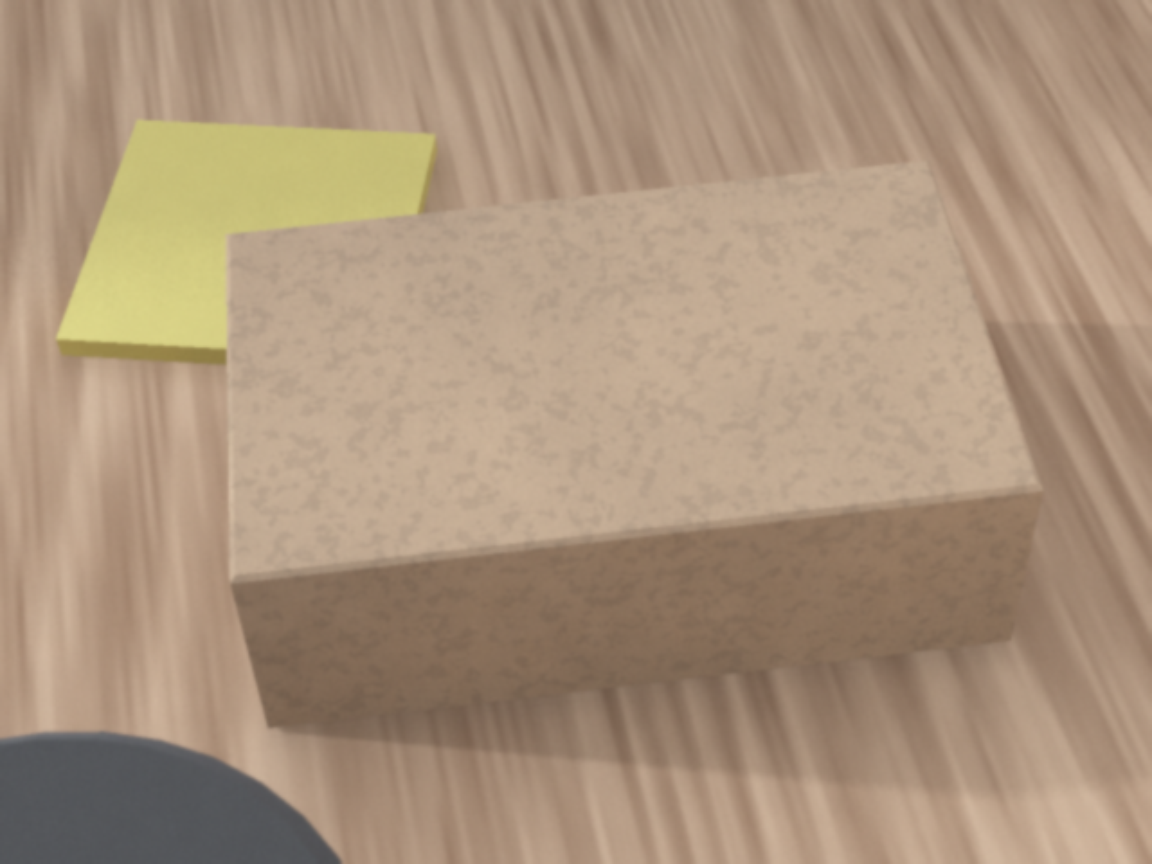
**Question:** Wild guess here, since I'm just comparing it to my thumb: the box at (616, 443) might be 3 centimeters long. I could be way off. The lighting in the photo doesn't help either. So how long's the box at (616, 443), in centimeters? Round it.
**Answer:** 11 centimeters end to end.

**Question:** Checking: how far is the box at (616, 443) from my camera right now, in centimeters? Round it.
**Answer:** It's roughly 30 centimeters from the lens.

